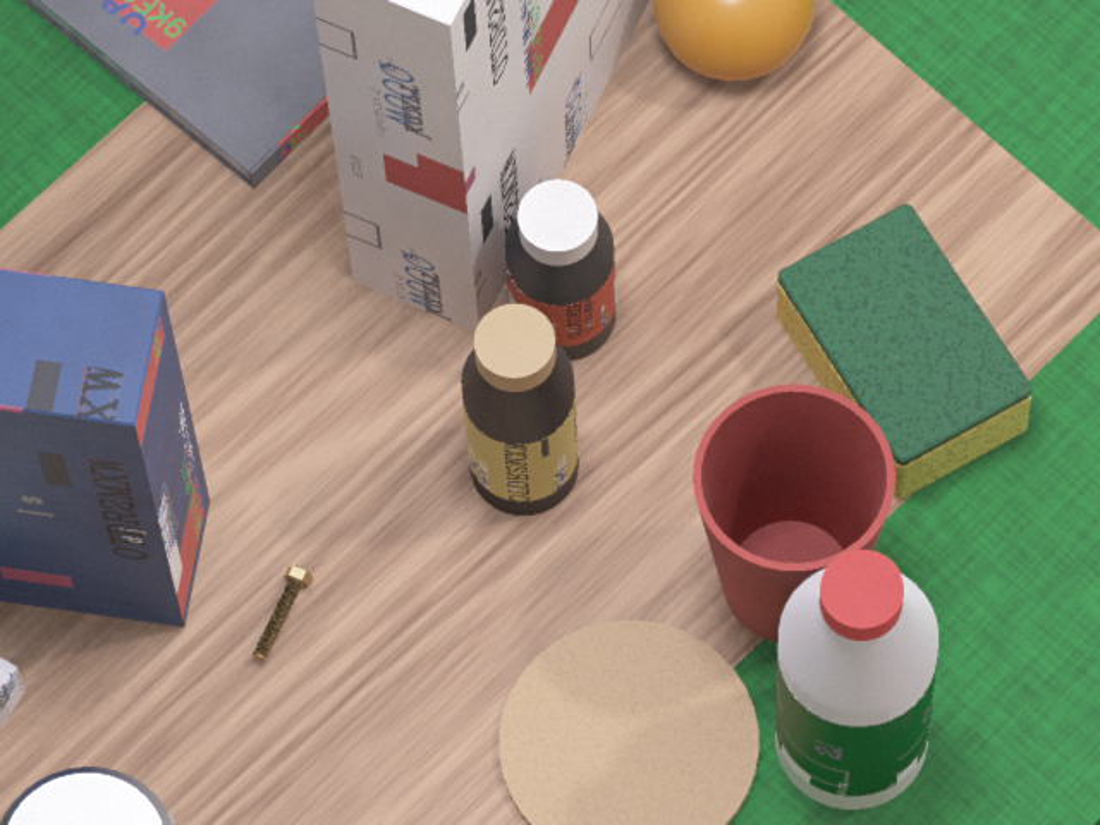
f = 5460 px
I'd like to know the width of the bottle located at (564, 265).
0.04 m
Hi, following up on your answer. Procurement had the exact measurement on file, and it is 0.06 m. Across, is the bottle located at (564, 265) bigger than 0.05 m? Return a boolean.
True
